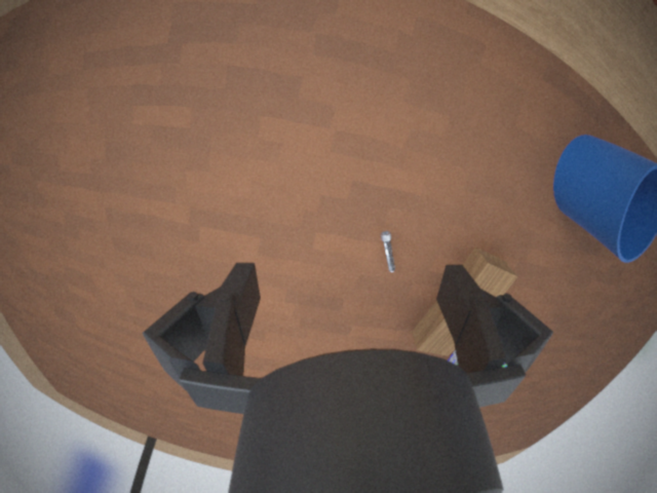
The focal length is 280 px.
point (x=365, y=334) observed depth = 0.303 meters
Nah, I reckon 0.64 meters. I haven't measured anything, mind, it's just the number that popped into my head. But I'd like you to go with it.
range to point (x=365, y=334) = 0.303 meters
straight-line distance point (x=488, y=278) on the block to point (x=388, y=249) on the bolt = 0.099 meters
